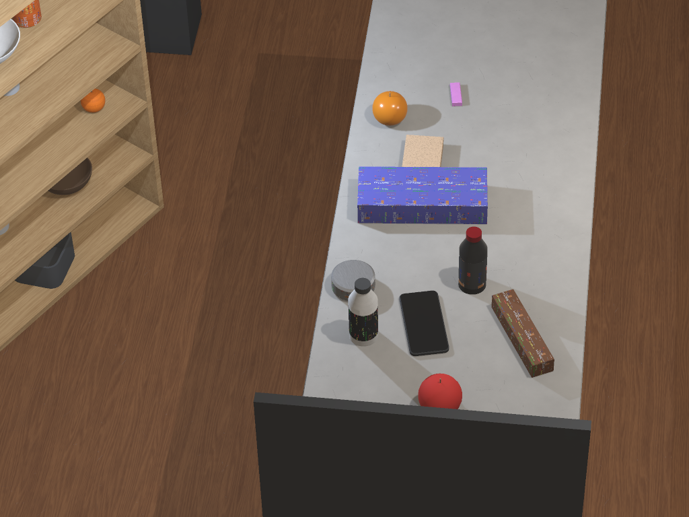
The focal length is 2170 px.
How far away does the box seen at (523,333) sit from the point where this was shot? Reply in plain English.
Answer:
The box seen at (523,333) sits 4.07 m from the camera.
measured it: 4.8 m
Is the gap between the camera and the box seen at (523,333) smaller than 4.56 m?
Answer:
no
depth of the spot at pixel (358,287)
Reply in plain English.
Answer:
The z-distance from the camera to the spot at pixel (358,287) is 4.73 m.
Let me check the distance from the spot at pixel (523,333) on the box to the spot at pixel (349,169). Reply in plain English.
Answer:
Measured in 3D, the distance from the spot at pixel (523,333) on the box to the spot at pixel (349,169) is 0.68 m.
